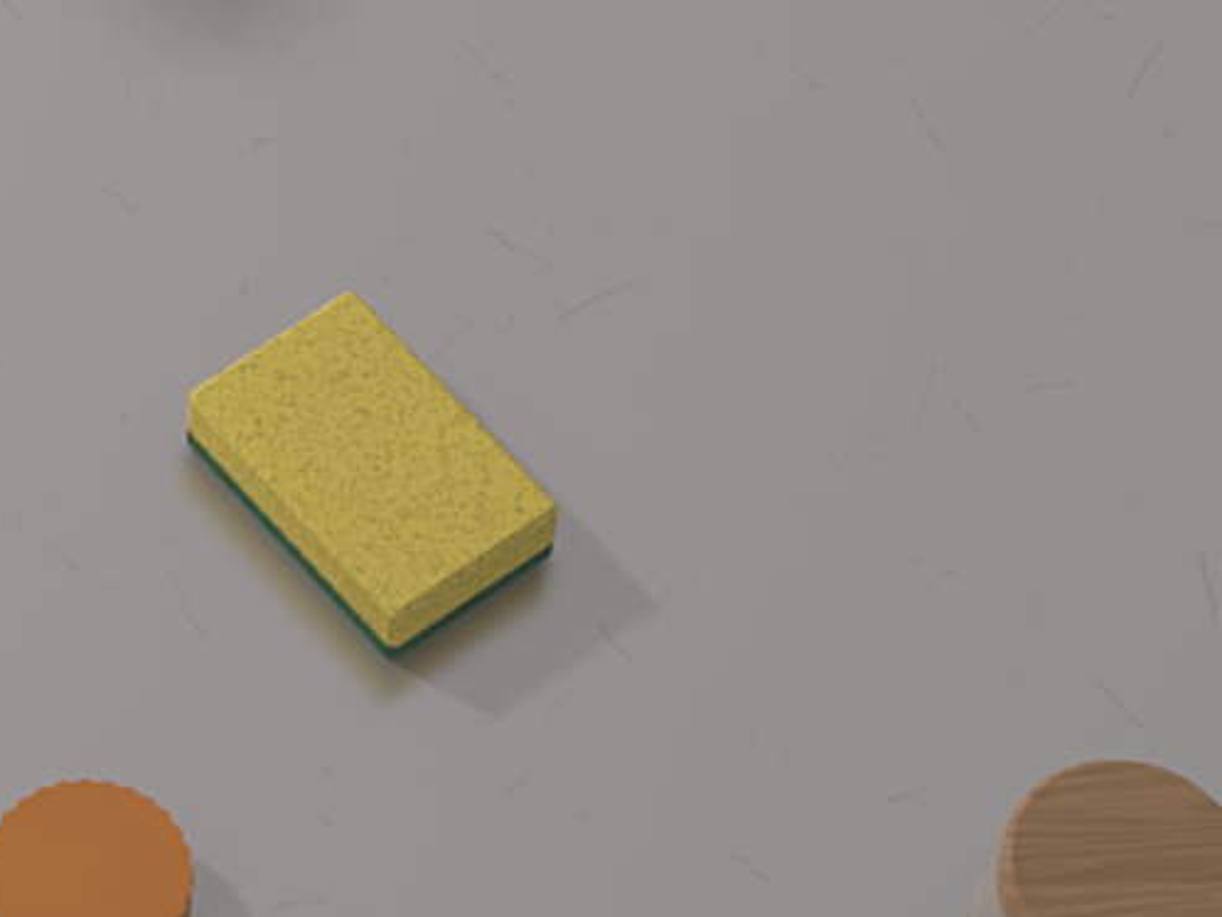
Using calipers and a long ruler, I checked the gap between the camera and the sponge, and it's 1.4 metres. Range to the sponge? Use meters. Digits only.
1.4

